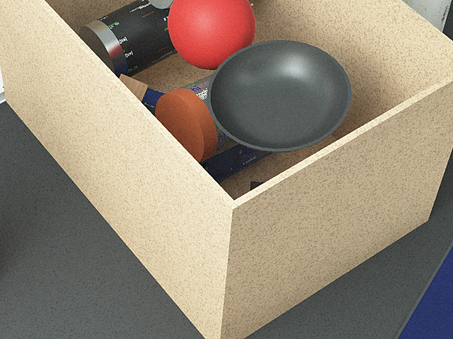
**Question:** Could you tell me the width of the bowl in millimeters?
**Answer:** 122 mm.

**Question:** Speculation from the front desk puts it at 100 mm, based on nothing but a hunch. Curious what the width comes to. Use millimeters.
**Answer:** 122 mm.

